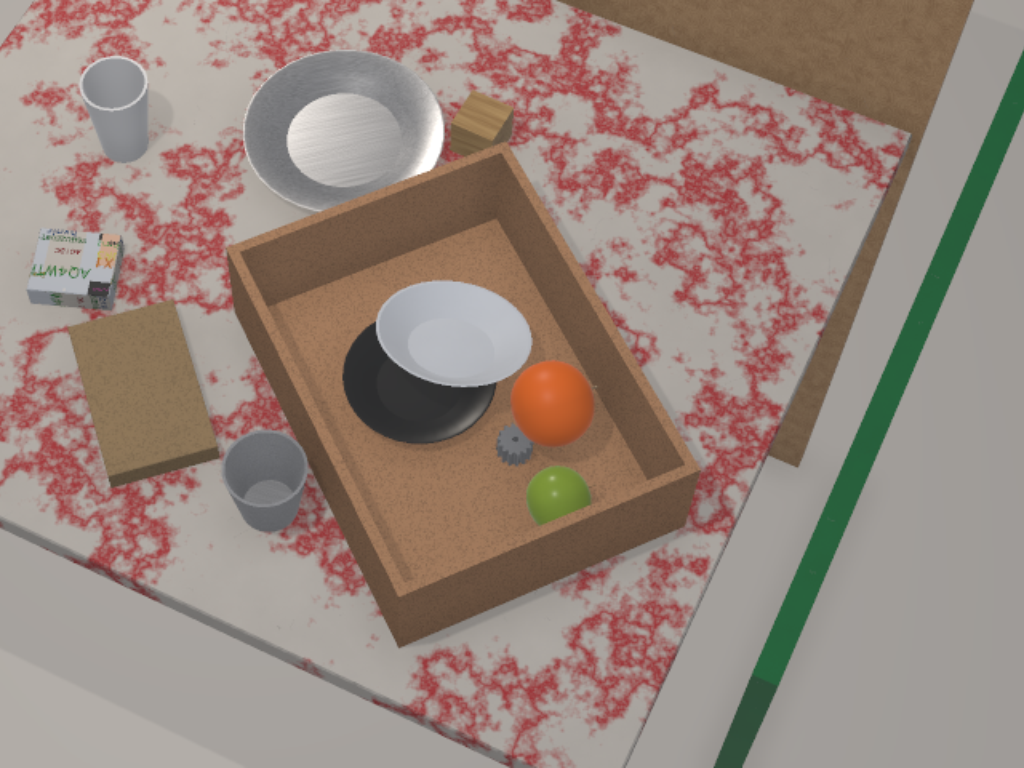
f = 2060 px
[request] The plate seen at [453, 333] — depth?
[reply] About 203 cm
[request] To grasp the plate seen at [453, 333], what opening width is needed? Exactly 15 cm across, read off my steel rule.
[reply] 15 cm
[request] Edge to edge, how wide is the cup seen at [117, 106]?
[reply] About 6 cm
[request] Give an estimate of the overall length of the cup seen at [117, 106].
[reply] About 11 cm
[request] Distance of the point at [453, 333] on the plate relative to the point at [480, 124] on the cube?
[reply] About 24 cm
